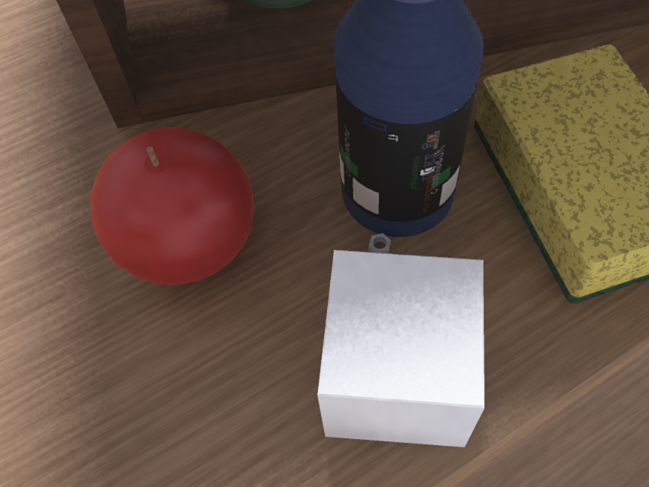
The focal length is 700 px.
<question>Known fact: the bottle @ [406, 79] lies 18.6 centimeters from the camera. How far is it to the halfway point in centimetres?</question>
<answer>9.3 centimetres</answer>
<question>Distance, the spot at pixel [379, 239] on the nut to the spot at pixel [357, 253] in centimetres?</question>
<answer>roughly 5.1 centimetres</answer>
